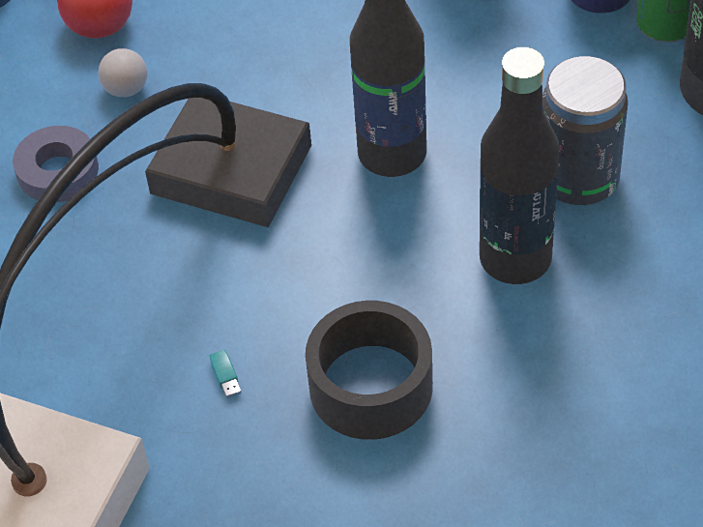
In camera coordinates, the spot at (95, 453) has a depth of 132 centimeters.
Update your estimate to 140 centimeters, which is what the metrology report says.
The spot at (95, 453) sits 140 centimeters from the camera.
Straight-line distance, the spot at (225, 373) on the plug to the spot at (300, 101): 31 centimeters.
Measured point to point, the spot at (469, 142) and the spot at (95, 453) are 46 centimeters apart.
